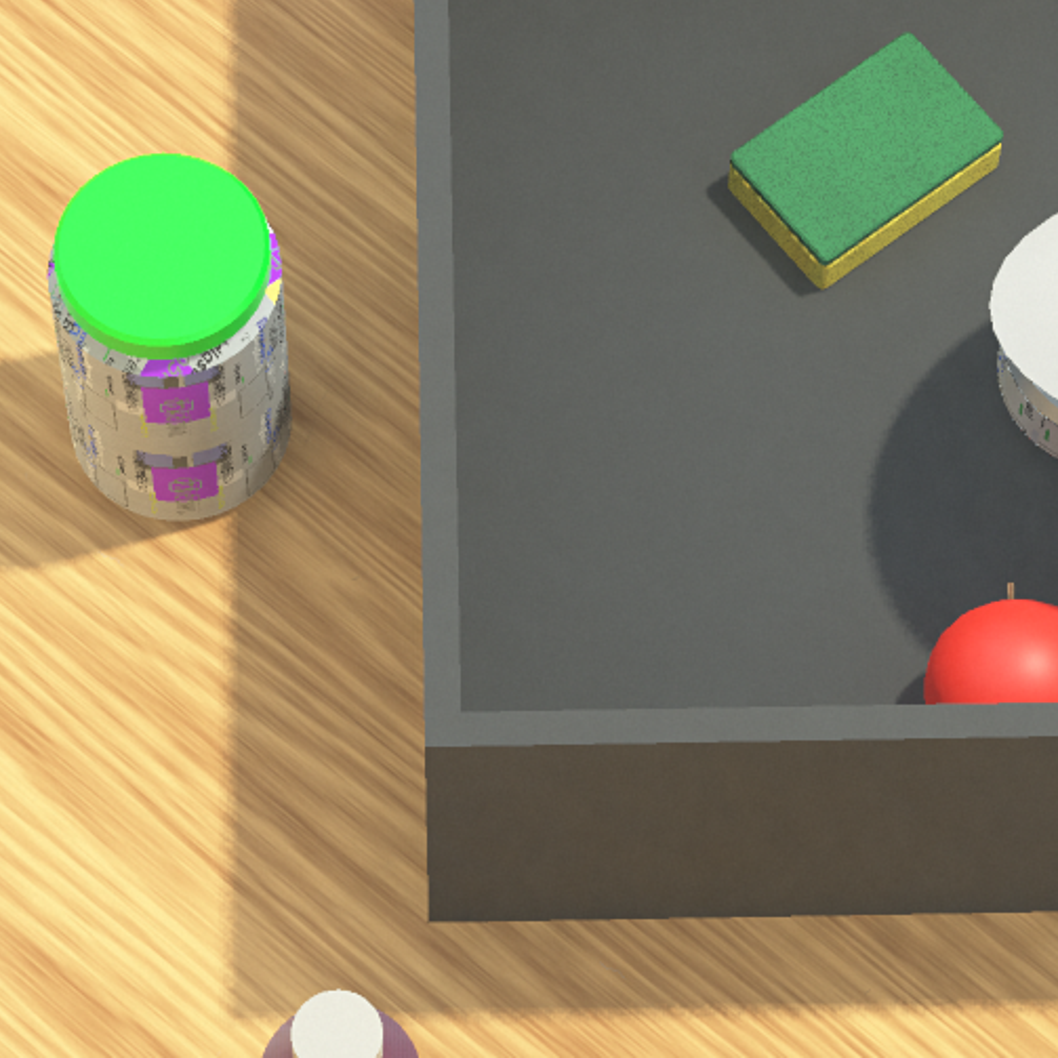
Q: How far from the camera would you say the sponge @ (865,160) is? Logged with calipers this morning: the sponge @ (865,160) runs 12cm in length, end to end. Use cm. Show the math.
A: Real size ≈ 12.0 cm (your figure)
Edge pixels: (766, 229), (963, 89)
Size in pixels = sqrt((963 - 766)^2 + (229 - 89)^2) = 242 px
Focal length ≈ 5480 px
Depth = focal length * real size / size in pixels = 5480 * 12.0 / 242 = 271.7 cm
